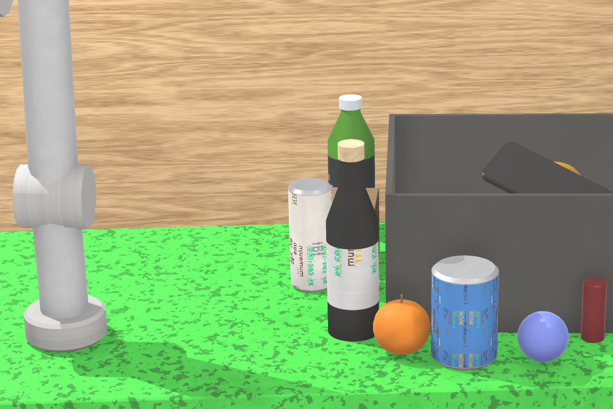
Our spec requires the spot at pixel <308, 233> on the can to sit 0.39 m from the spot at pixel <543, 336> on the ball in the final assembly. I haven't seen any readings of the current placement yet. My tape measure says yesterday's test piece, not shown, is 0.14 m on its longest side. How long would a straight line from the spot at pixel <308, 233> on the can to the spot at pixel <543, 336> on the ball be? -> I get 0.34 m.
